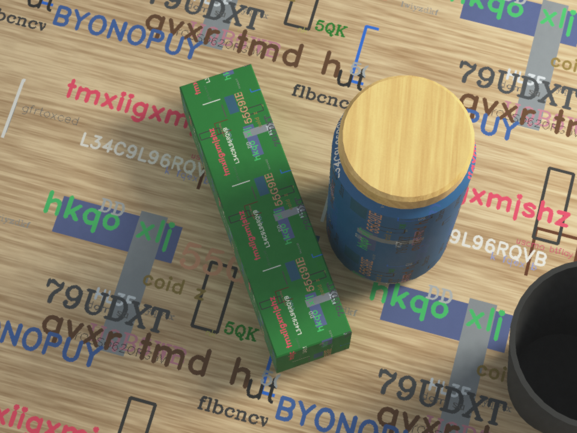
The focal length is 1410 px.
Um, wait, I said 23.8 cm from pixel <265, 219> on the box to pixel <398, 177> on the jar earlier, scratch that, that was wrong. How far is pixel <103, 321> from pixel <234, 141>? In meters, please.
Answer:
0.134 m.
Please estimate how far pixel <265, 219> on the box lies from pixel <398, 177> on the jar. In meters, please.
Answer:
0.129 m.
